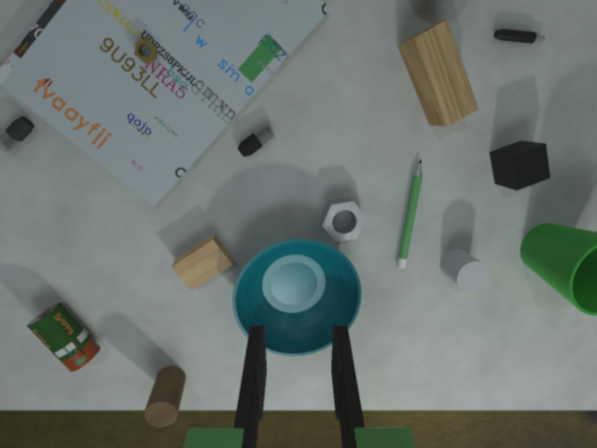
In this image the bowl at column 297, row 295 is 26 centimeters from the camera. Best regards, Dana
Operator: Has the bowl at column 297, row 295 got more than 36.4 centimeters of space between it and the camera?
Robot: No.
